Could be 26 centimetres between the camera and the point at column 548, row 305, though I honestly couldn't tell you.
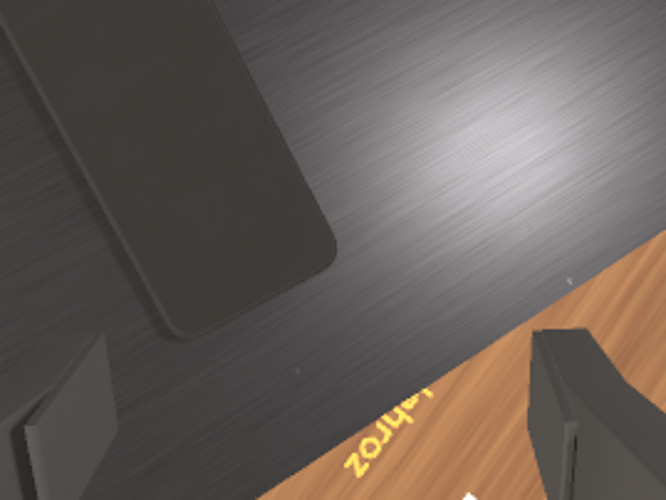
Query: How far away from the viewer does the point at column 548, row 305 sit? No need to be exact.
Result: about 34 centimetres
